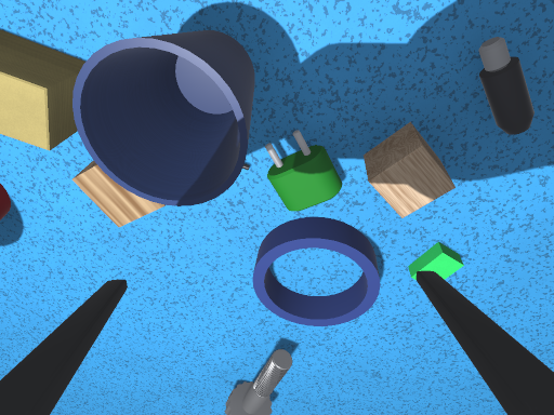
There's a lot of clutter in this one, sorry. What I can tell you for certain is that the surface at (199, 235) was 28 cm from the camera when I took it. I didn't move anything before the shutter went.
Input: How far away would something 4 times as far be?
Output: 112 cm.
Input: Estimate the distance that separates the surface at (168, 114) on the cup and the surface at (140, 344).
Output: 28 cm.
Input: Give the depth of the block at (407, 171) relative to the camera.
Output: 19 cm.
